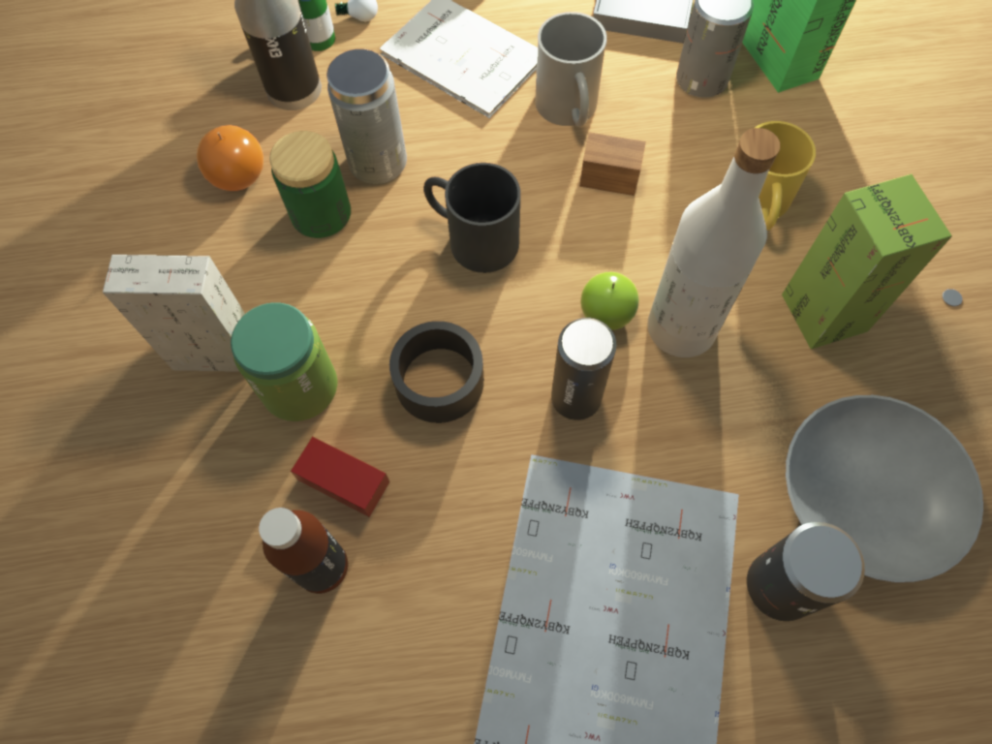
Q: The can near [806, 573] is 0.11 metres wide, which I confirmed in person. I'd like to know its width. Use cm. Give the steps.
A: True size = 11.0 cm (given)
So the width is 11.0 cm.
